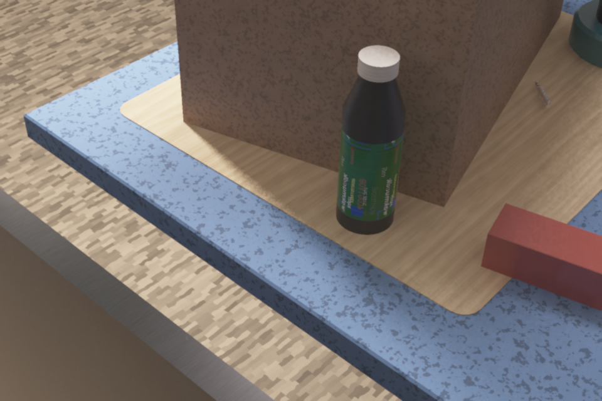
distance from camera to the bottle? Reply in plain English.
The depth at the bottle is 68.1 cm.

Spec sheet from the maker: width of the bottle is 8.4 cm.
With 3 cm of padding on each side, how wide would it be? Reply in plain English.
That comes to 14.4 cm.

